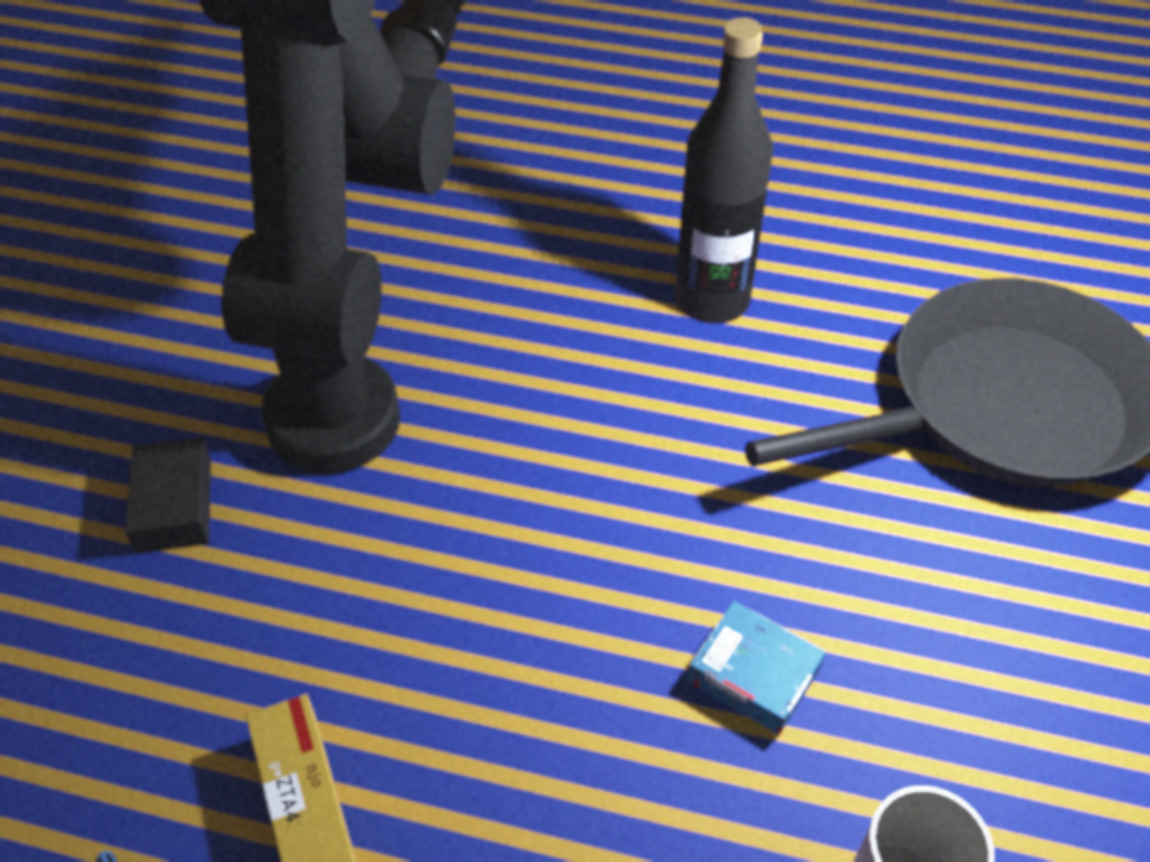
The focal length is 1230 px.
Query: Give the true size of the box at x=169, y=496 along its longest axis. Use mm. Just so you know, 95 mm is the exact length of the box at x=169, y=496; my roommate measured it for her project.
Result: 95
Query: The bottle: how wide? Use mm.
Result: 72
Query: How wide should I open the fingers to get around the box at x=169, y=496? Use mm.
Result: 66
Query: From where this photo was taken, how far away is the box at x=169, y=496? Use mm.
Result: 1026
